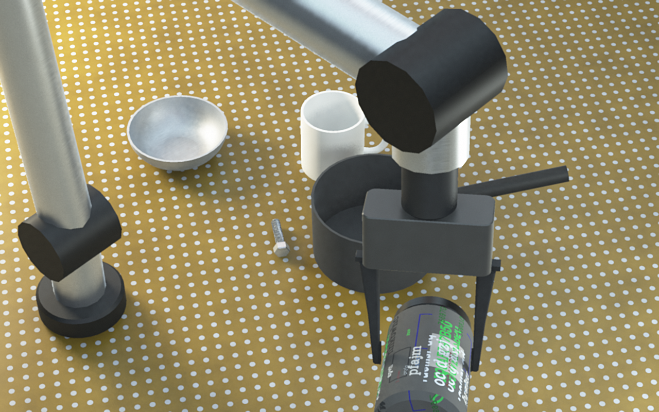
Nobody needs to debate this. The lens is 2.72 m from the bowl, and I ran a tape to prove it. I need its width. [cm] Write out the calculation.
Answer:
Distance ~ 272.0 cm (from the question)
Endpoints: (127, 133), (226, 133)
Apparent size = 226 - 127 = 99 px
Focal length ~ 1420 px
Physical size = distance * apparent size / focal length = 272.0 * 99 / 1420 = 19.0 cm
